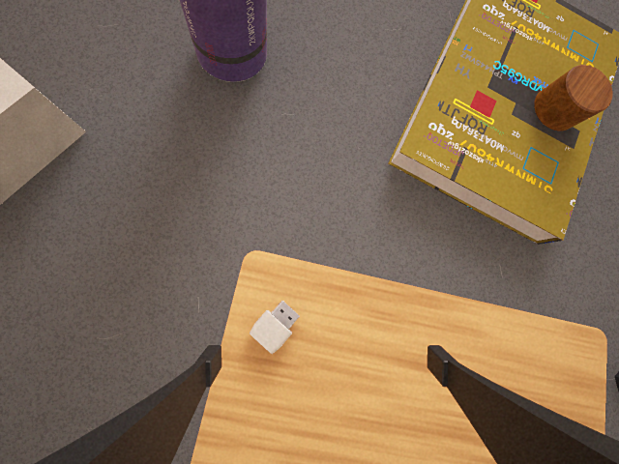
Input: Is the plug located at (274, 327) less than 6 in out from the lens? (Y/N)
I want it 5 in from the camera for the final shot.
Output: N.
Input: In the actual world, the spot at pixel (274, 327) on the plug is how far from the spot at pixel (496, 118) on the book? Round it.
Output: 9 in.
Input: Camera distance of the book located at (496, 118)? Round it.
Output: 9 in.
